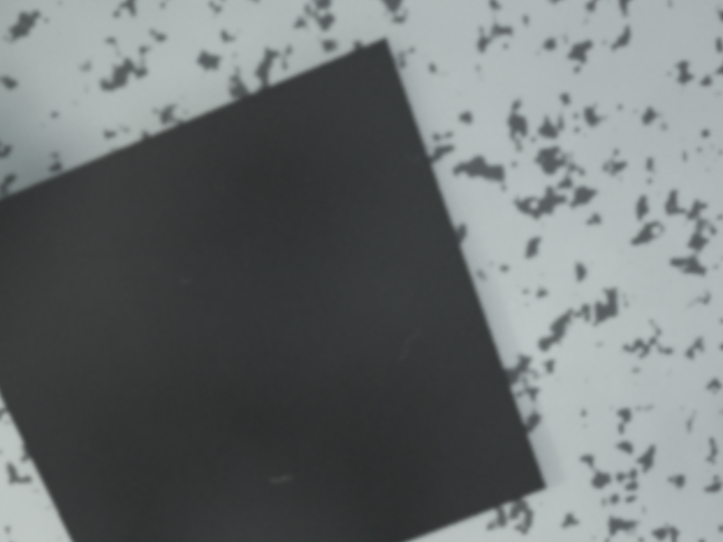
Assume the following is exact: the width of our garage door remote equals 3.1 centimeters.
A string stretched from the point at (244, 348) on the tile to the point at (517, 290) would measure 4.2 centimeters.
